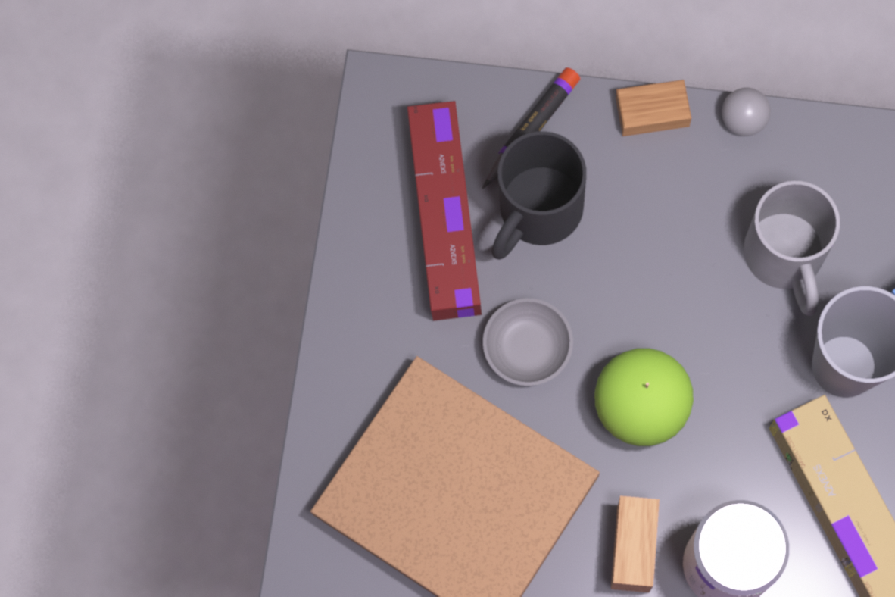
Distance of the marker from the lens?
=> About 153 centimeters from the camera.
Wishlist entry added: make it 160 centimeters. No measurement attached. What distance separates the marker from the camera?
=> It's 153 centimeters away.
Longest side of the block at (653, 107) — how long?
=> Probably 6 centimeters.
